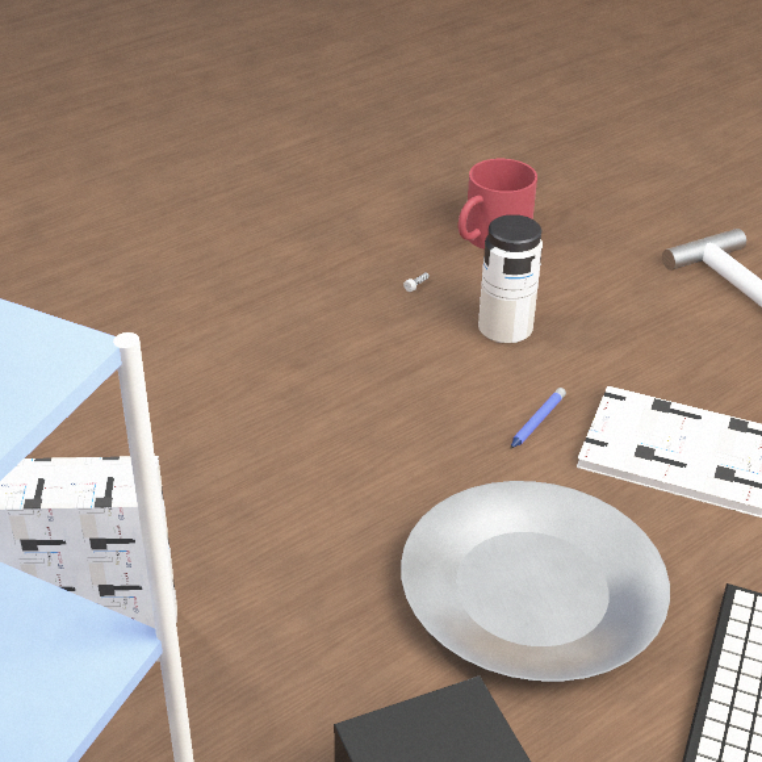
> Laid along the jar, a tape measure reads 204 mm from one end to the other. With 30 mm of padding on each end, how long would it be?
264 mm
